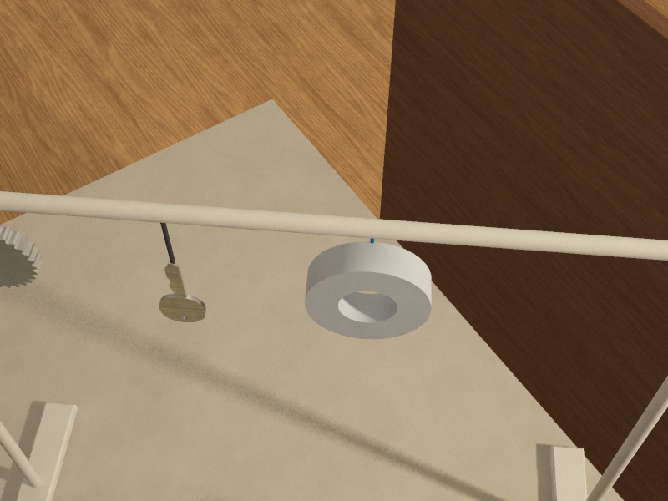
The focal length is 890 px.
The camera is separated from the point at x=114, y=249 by 0.979 metres.
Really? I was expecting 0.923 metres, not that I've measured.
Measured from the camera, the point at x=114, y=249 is 0.979 metres away.
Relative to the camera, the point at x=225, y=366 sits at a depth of 0.895 metres.
